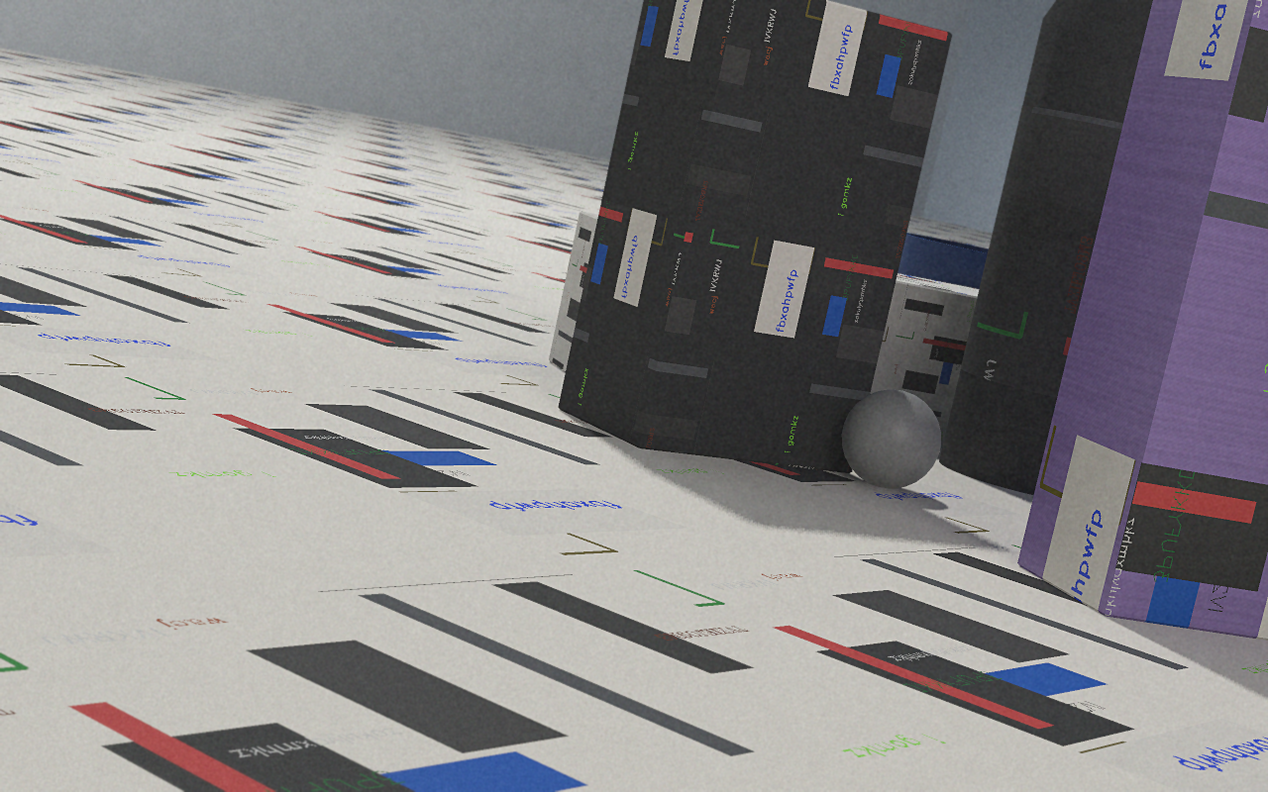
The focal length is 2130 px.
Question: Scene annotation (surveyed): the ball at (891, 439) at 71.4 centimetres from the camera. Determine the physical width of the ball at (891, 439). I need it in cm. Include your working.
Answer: Distance = 71.4 cm (given)
Endpoints: (842, 439), (940, 439)
Size in pixels = 940 - 842 = 98 px
True size = distance × size in pixels / focal length = 71.4 × 98 / 2130 = 3.3 cm
